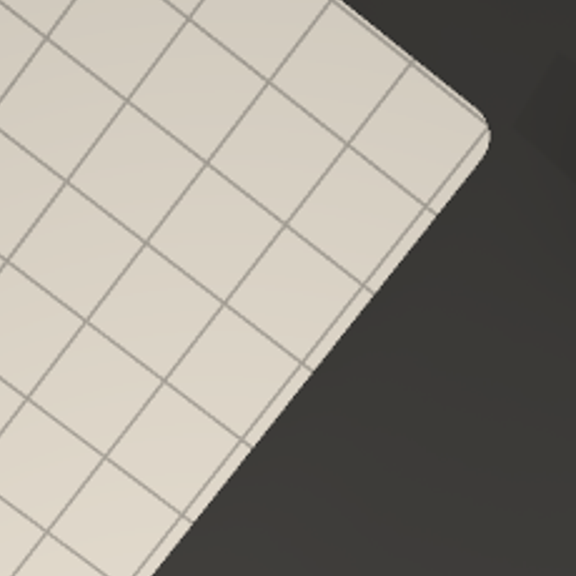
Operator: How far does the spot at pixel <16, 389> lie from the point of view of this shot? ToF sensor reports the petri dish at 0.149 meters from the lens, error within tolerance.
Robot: 0.311 meters
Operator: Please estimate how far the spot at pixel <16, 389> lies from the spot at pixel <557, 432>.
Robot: 0.188 meters
